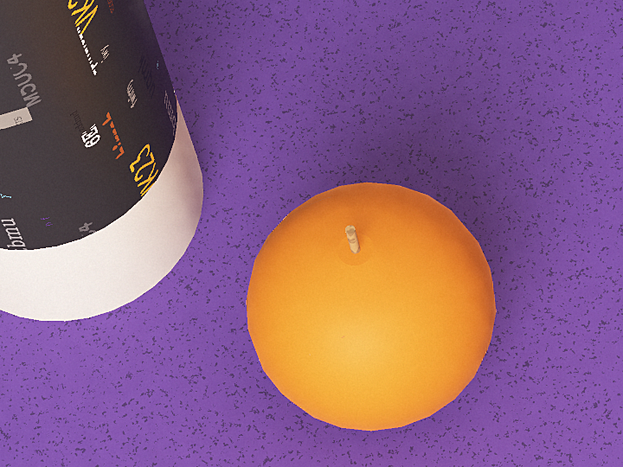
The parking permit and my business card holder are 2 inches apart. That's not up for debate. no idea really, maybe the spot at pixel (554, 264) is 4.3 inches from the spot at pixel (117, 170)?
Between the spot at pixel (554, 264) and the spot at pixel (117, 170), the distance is 4.9 inches.
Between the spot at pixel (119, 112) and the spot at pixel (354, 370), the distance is 3.5 inches.
